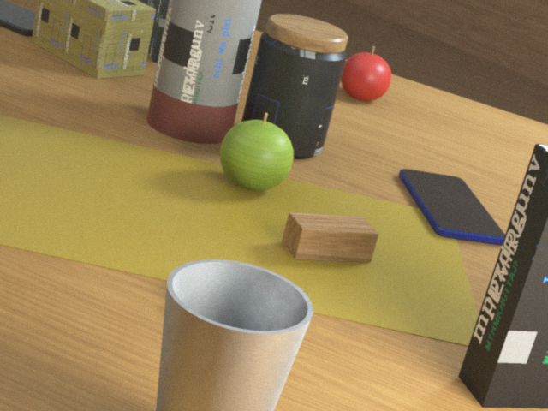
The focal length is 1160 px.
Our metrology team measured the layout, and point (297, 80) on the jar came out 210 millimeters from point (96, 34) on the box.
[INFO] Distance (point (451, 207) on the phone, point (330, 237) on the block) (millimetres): 174
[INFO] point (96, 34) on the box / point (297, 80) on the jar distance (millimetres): 210
